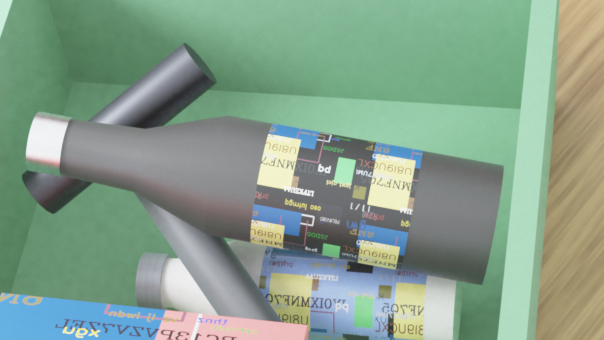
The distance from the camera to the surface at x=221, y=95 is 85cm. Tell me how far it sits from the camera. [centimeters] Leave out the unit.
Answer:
85
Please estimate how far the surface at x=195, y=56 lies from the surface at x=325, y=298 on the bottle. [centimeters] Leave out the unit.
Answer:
11.7
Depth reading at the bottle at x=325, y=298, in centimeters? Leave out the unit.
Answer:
72.7
